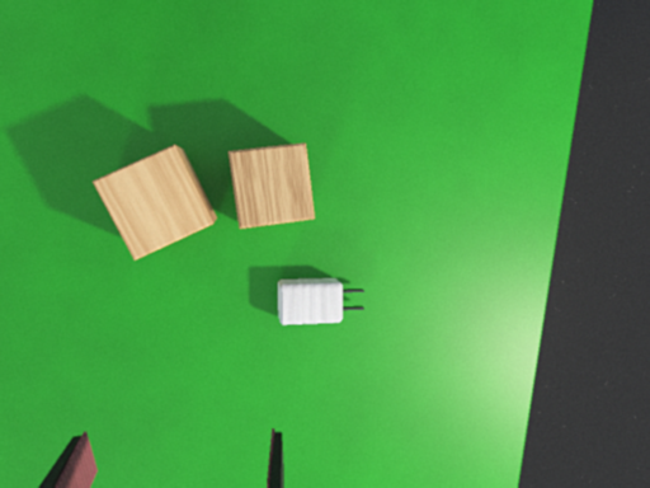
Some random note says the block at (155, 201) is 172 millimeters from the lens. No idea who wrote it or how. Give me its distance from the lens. About 304 millimeters
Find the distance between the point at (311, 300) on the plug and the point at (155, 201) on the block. About 122 millimeters
